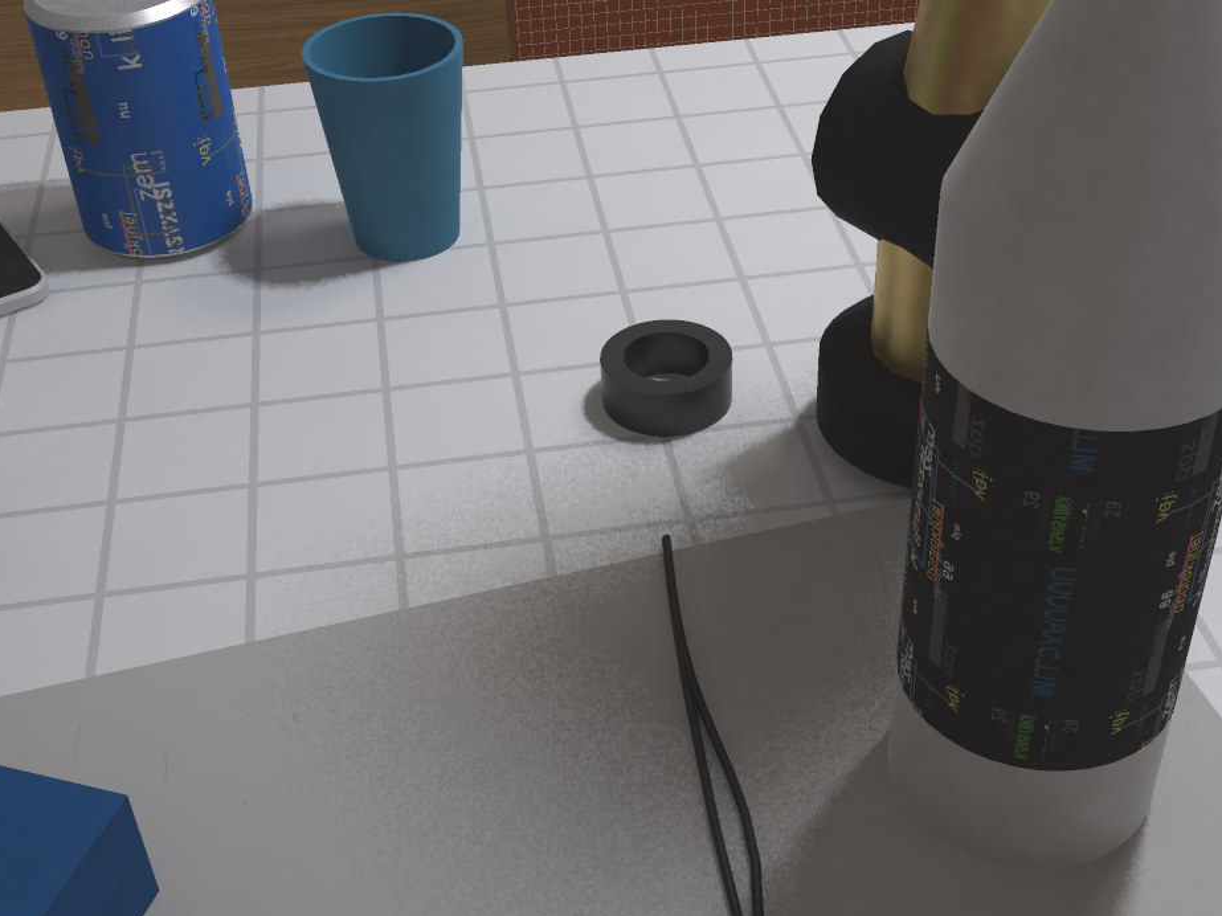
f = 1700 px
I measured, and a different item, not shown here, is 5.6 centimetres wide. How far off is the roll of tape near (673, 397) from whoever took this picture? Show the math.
Physical size ≈ 4.7 cm
Opposite edges: (601, 377), (731, 377)
Apparent size = 731 - 601 = 130 px
Depth = focal length · physical size / apparent size = 1700 · 4.7 / 130 = 61.5 cm
